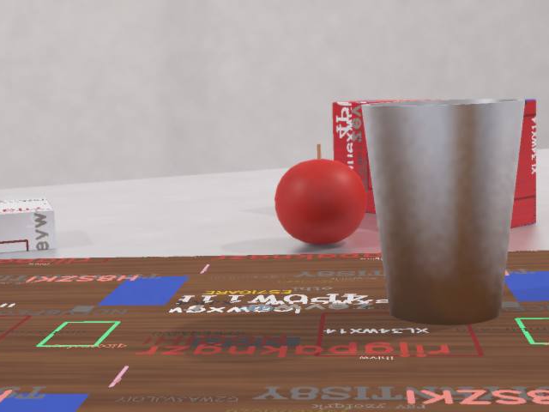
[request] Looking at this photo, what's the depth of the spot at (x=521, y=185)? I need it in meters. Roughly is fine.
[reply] 0.69
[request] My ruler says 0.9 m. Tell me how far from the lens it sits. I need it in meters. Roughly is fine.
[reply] 0.9
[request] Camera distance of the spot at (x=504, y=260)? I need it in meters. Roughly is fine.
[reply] 0.57
